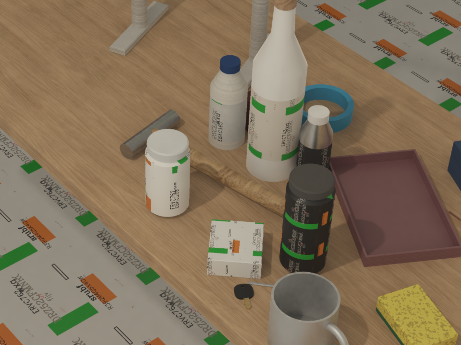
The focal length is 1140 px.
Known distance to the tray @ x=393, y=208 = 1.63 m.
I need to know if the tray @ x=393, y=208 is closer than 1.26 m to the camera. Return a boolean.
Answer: false
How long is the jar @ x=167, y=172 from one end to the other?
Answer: roughly 0.13 m
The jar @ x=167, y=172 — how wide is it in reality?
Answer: roughly 0.06 m
